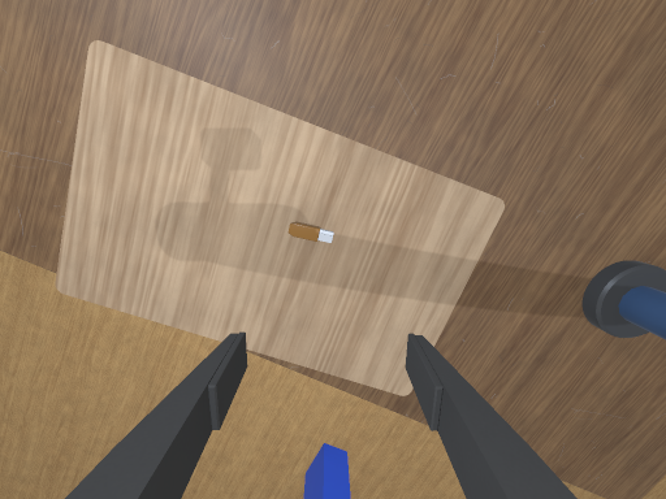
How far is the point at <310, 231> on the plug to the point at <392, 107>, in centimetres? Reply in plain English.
14.9 cm or so.

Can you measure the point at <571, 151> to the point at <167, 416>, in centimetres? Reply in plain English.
~39.7 cm

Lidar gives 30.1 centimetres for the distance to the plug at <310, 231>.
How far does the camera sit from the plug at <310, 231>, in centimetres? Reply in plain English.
It's 30.1 cm, as stated.

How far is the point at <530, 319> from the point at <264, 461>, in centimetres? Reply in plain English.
It comes to 168.6 cm.

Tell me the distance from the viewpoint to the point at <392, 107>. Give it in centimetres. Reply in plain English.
That's 28.7 cm.

